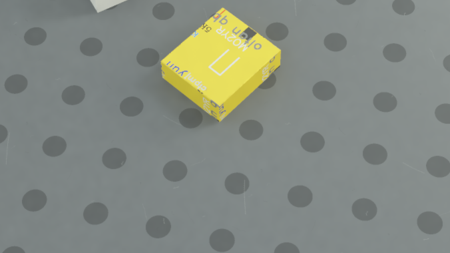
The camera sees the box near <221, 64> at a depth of 92.5 centimeters.
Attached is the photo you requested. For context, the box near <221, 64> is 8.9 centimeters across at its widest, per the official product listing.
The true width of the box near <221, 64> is 8.9 centimeters.
